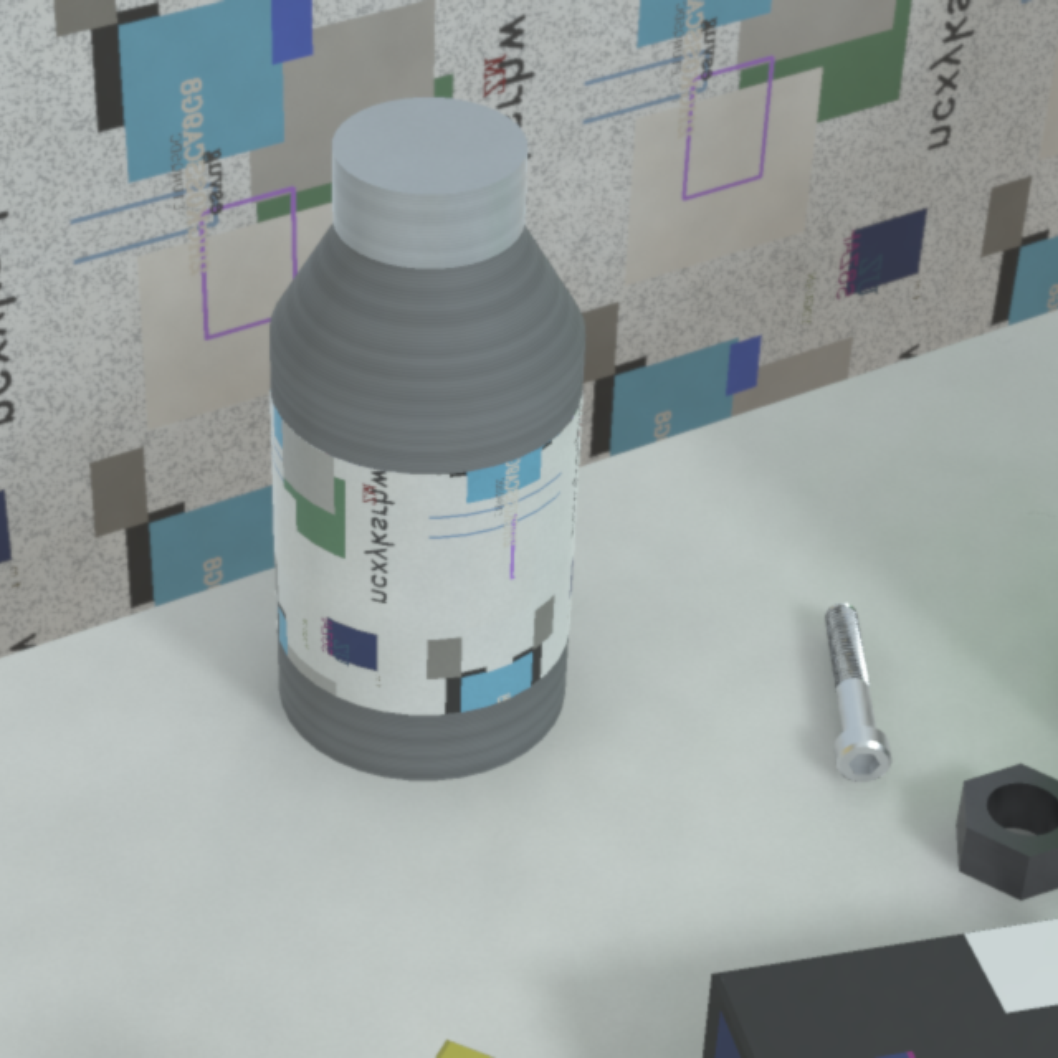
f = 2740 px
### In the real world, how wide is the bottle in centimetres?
About 4.9cm.

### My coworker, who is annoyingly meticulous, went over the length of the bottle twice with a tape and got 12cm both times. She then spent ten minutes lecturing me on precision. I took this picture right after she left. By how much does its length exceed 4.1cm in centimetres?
7.9cm.

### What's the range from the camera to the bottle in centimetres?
About 44.1cm.

